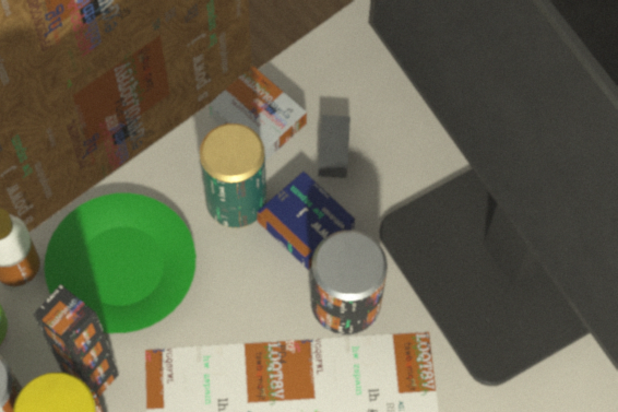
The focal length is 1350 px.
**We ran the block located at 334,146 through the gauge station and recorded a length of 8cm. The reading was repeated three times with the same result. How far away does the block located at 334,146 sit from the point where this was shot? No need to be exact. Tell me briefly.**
The camera is 175cm from the block located at 334,146.

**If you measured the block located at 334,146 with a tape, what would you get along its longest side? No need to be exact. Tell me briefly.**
The stated value is 8cm.

